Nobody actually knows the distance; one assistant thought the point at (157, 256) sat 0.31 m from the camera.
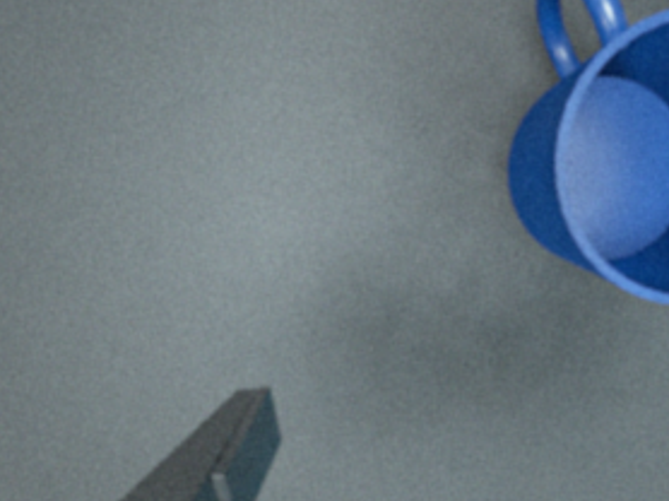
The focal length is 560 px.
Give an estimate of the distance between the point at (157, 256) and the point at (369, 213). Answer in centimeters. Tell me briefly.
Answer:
About 9.6 centimetres apart.
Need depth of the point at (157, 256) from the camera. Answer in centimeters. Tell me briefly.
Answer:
Close to 28 centimetres.
